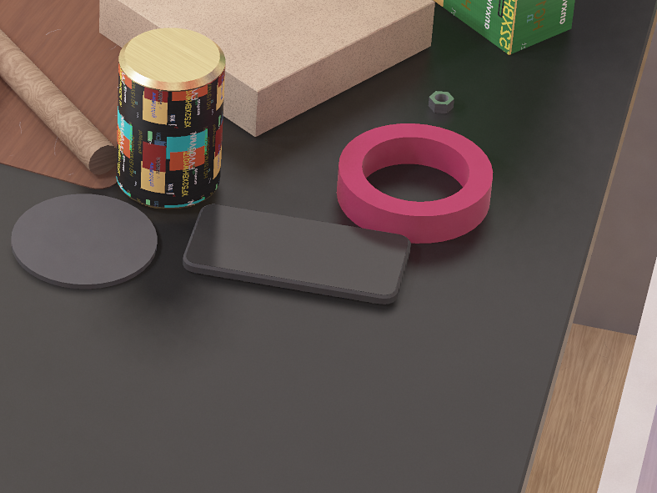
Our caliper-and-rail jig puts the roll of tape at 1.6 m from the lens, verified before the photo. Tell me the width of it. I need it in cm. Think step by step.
Distance from the camera = 160.0 cm, as given
Edge pixels: (337, 176), (490, 190)
Size in the image = √((490 - 337)² + (190 - 176)²) = 154 px
Focal length ≈ 3080 px
Physical size = distance from the camera × size in the image / focal length = 160.0 × 154 / 3080 = 8.0 cm
